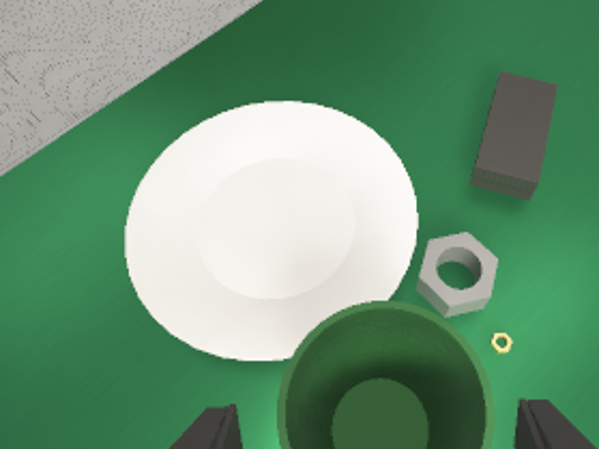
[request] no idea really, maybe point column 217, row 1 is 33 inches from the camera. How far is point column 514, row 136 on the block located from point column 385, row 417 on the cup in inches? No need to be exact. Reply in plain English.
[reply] Looks like 7 inches.
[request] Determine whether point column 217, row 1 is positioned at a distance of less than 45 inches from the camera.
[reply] no
